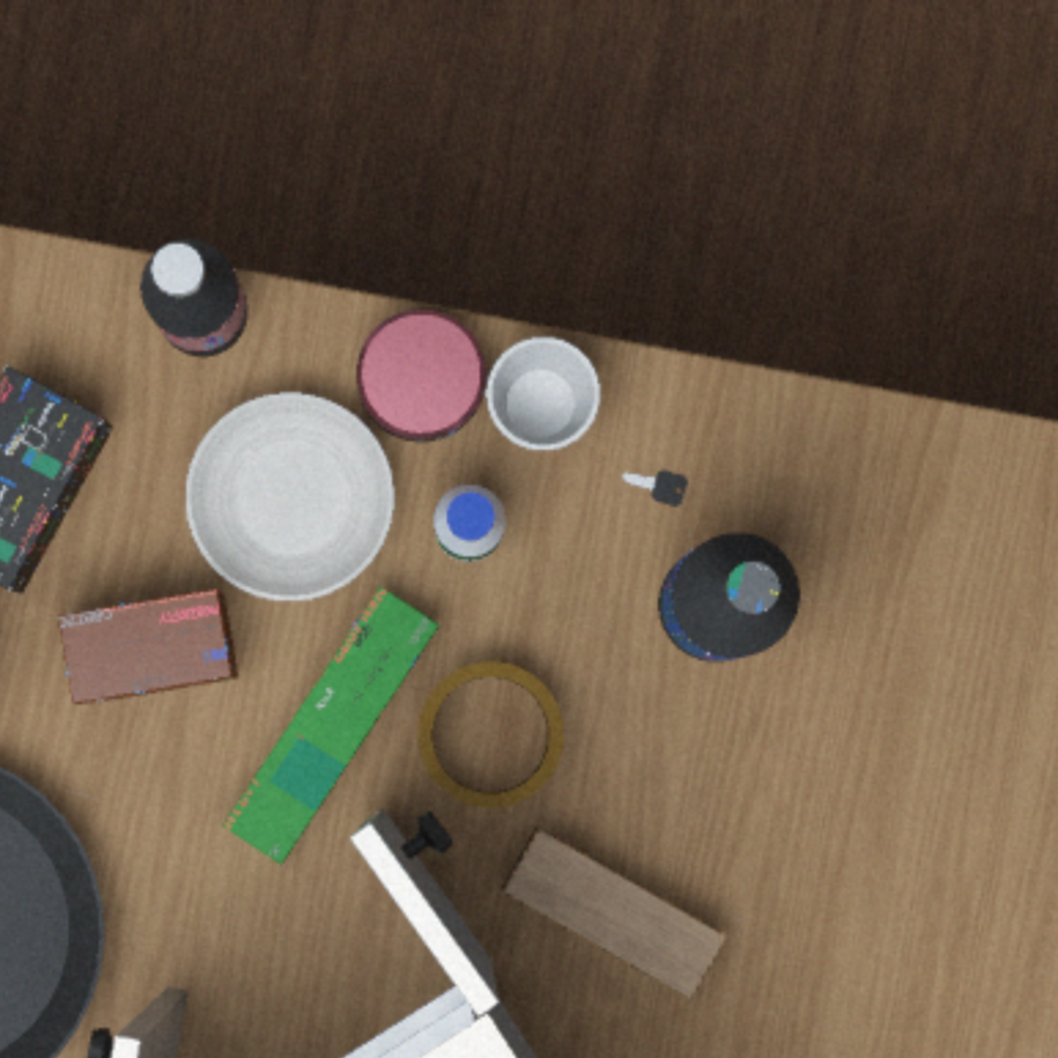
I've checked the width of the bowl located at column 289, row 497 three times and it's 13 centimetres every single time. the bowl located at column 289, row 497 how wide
13 centimetres.
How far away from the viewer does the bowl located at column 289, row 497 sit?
Roughly 239 centimetres.
